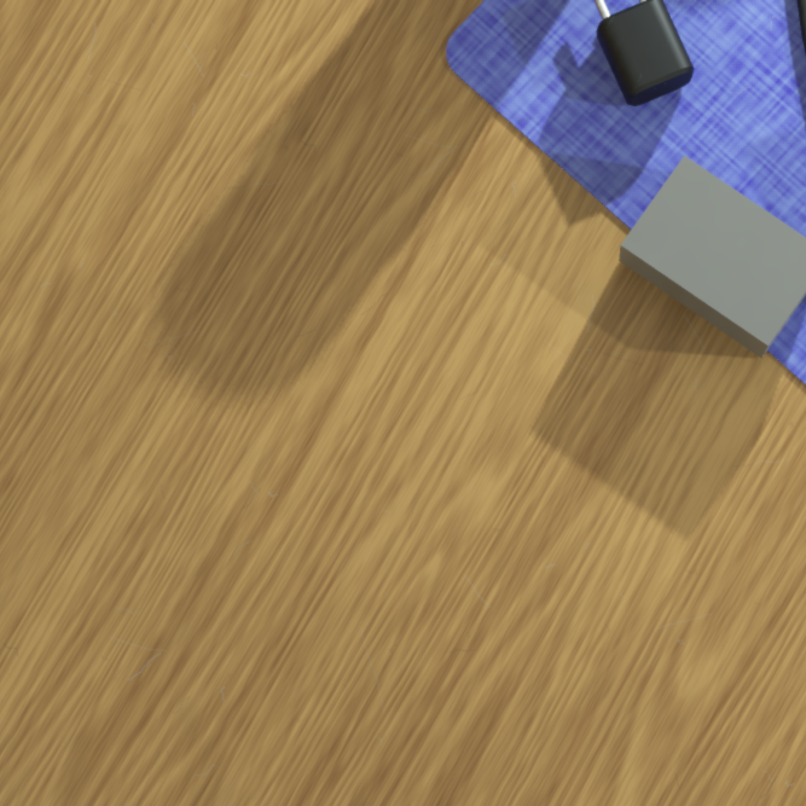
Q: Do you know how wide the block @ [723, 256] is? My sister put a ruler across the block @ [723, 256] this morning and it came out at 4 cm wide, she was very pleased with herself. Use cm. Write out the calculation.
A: Real span = 4.0 cm, as given
There's nothing to calculate: the width is 4.0 cm.
